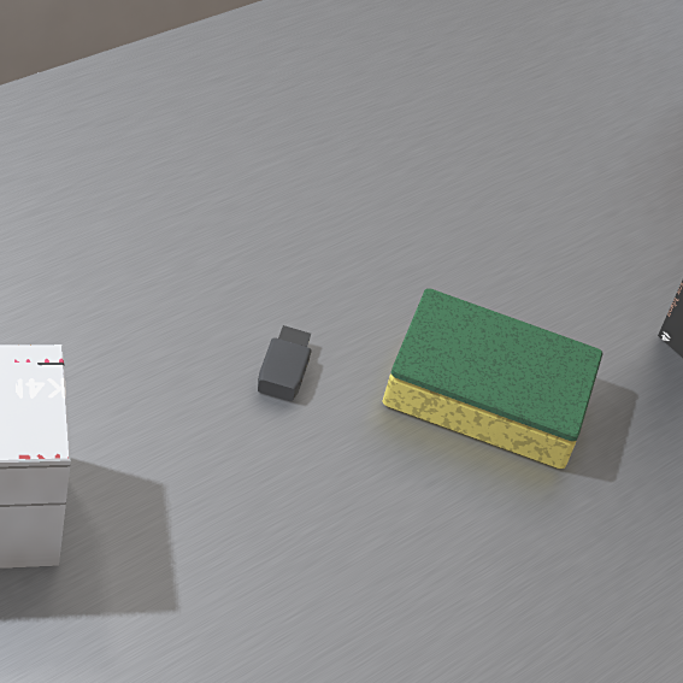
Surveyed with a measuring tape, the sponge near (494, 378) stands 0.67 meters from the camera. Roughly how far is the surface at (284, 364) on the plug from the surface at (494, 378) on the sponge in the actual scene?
0.08 meters
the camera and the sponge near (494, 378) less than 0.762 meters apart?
yes
